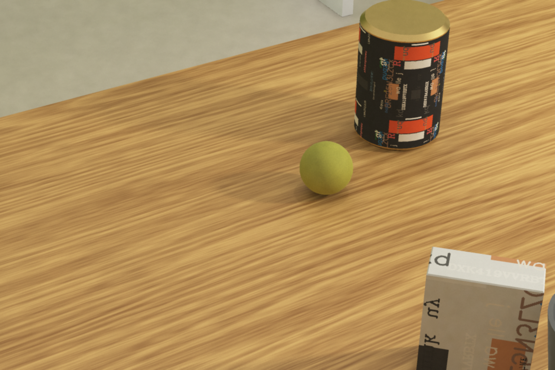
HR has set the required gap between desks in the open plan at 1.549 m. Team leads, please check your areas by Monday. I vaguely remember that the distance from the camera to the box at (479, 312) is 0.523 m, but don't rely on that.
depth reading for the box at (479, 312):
0.695 m
